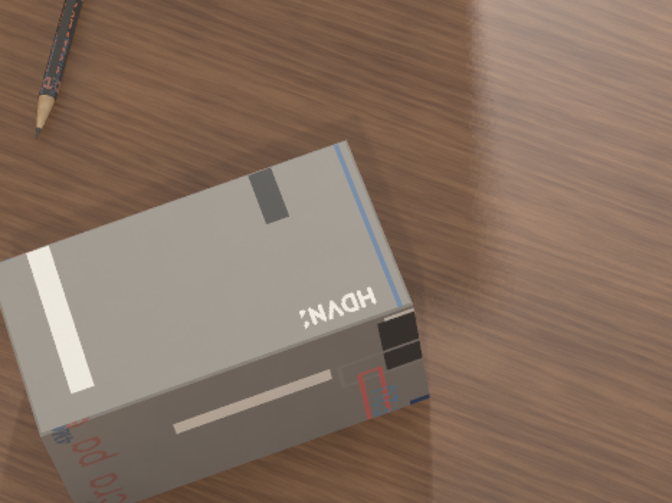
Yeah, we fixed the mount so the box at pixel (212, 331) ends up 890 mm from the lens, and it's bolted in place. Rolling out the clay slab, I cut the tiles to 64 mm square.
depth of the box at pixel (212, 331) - 890 mm.
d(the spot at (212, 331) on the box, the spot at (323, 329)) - 37 mm.
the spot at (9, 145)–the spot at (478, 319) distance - 197 mm.
